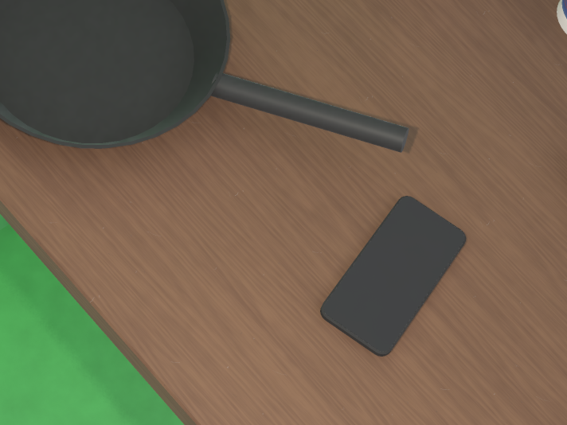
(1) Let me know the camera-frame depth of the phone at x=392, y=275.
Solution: It's roughly 122.6 cm from the lens.
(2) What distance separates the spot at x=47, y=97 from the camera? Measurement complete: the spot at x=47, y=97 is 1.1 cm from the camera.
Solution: About 125.2 cm, going by the photo. Is 1.1 cm a typo?
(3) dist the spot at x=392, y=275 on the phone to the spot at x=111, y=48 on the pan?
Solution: Approximately 32.1 cm.
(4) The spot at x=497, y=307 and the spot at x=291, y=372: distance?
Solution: 19.2 cm
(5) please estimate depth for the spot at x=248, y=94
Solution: 123.5 cm from the camera.
